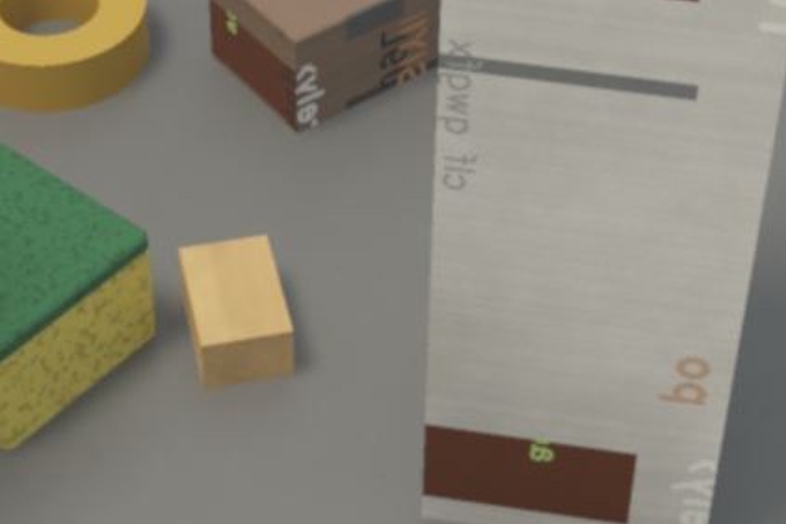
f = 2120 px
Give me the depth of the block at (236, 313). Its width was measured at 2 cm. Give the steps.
Physical size = 2.0 cm (from the question)
Edges: (188, 322), (282, 300)
Apparent size = √((282 - 188)² + (322 - 300)²) = 97 px
Distance = focal length · physical size / apparent size = 2120 · 2.0 / 97 = 43.7 cm
